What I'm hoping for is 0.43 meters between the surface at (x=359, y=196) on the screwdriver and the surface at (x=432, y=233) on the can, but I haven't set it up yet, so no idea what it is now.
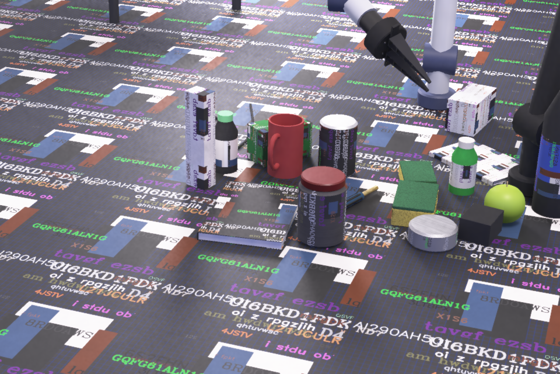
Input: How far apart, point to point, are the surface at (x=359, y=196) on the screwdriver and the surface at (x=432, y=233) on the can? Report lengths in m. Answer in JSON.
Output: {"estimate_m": 0.21}
